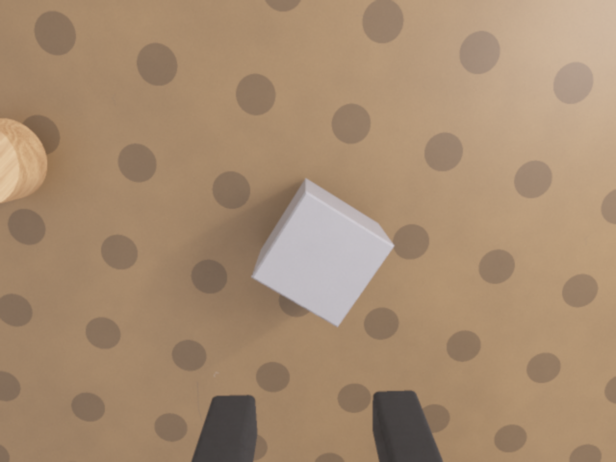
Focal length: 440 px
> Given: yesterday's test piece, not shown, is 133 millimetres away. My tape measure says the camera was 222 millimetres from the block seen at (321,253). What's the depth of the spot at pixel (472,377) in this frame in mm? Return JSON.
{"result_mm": 299}
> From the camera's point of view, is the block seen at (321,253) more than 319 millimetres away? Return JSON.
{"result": false}
